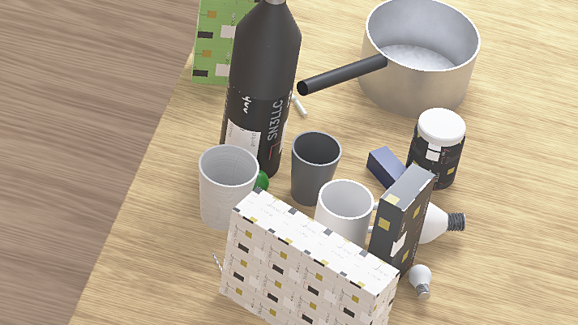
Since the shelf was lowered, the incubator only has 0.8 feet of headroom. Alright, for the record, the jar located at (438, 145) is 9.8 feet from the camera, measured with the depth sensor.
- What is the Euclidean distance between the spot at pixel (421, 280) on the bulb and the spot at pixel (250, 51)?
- 1.5 feet.
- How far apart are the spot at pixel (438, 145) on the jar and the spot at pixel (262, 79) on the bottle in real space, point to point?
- 1.1 feet.
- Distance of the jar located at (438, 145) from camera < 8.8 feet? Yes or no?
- No.
